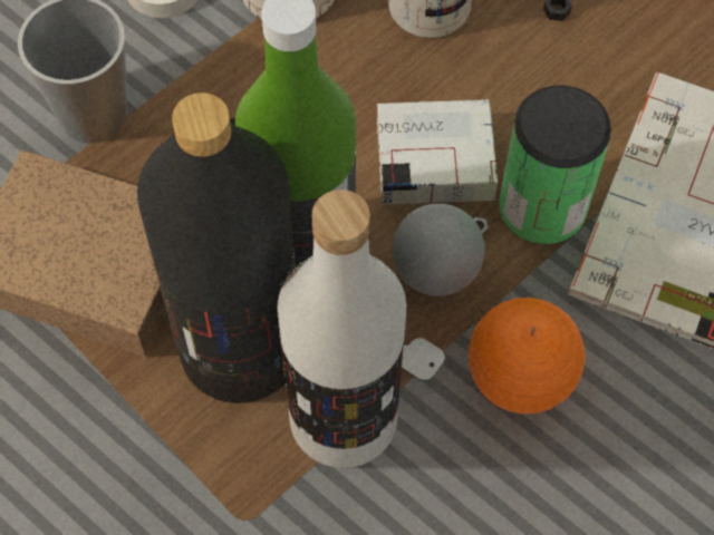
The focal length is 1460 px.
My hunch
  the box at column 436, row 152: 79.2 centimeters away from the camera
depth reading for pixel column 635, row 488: 101 centimeters
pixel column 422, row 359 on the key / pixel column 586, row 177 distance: 17.4 centimeters
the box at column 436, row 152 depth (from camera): 109.4 centimeters
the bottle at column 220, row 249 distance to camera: 82.4 centimeters
